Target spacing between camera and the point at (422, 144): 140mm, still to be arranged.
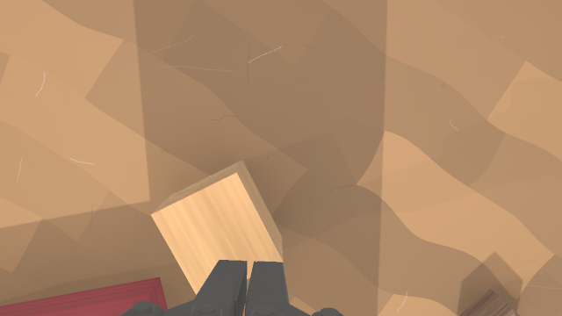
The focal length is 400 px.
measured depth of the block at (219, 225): 145mm
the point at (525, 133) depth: 171mm
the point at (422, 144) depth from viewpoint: 171mm
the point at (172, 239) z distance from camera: 146mm
